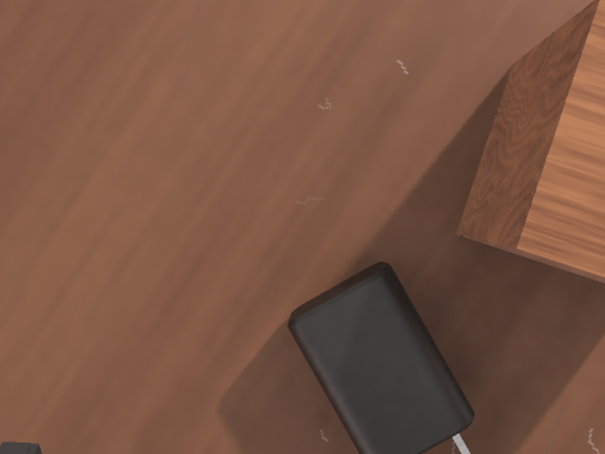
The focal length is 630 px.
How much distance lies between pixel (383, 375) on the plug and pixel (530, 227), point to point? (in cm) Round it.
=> 4
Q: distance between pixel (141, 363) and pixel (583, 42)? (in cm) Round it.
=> 11
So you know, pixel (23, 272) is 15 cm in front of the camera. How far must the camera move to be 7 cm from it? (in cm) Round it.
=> 8
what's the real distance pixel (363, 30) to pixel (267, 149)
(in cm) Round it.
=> 4
